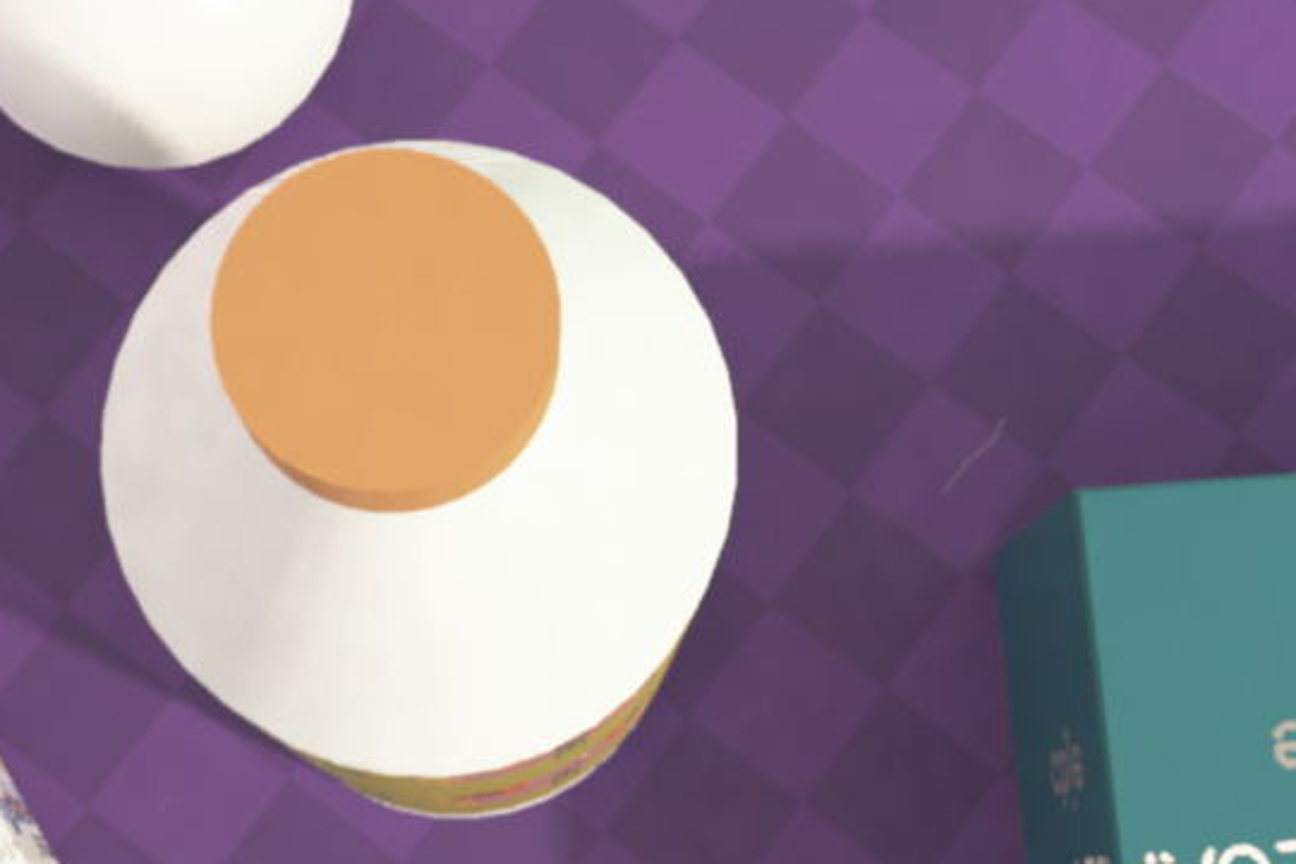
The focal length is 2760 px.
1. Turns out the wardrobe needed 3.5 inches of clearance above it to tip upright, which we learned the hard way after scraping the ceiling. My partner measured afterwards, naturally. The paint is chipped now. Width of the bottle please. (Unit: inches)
Something like 2.7 inches.
